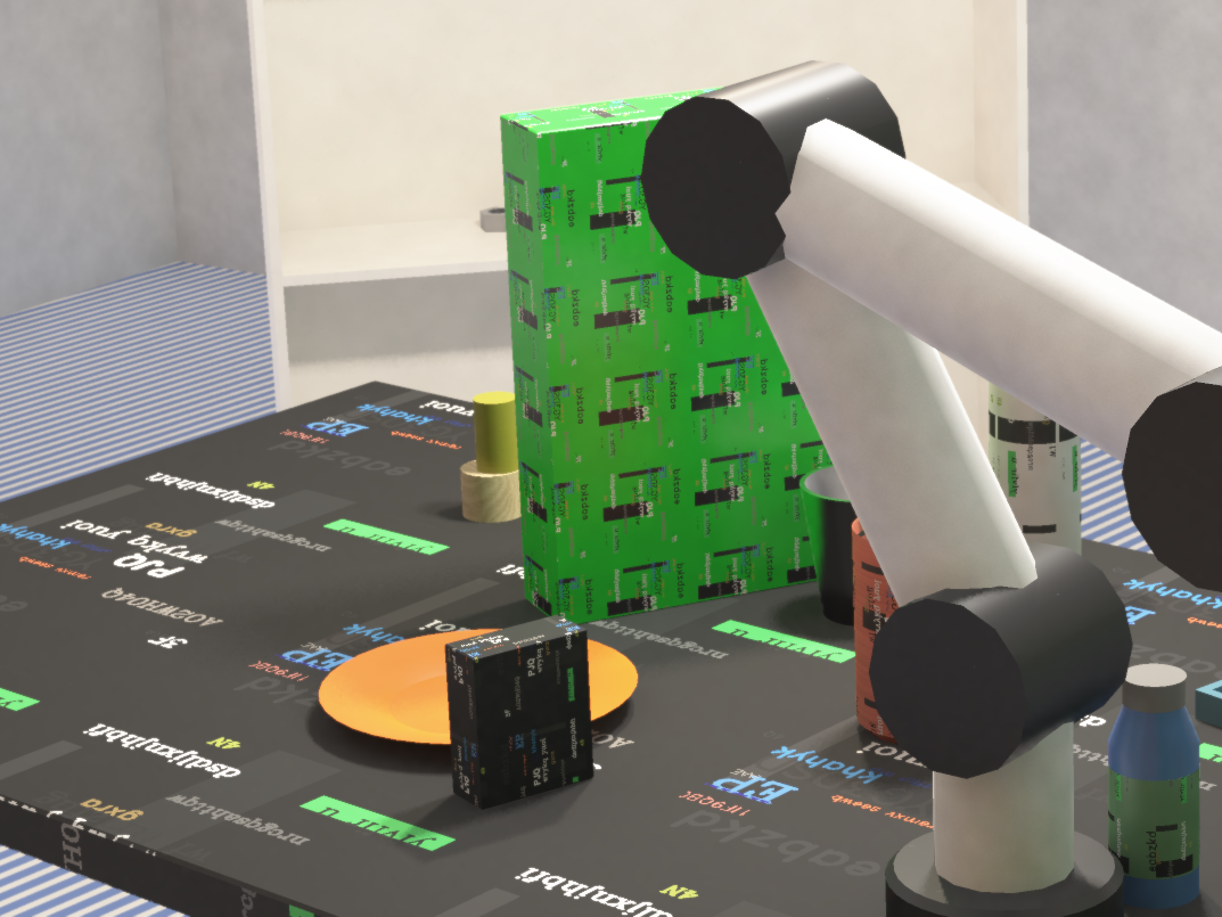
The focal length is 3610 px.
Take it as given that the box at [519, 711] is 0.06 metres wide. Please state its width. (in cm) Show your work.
True size = 6.0 cm, as given
There's nothing to calculate: the width is 6.0 cm.
